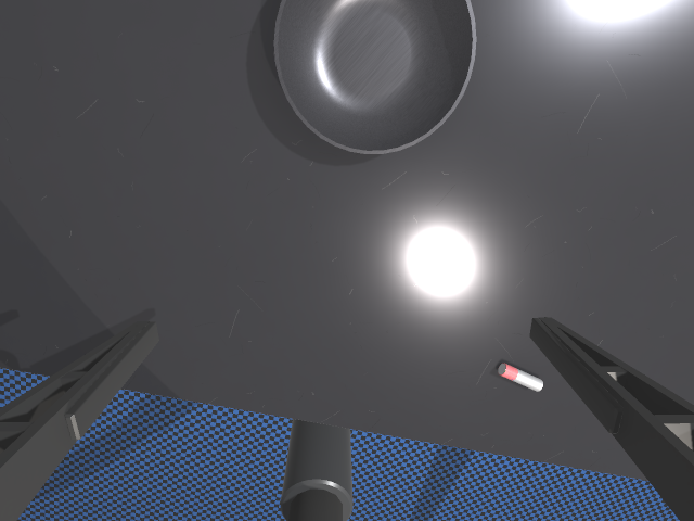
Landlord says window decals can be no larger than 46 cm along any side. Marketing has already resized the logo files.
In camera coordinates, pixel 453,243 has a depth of 42 cm.
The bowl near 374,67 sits 36 cm from the camera.
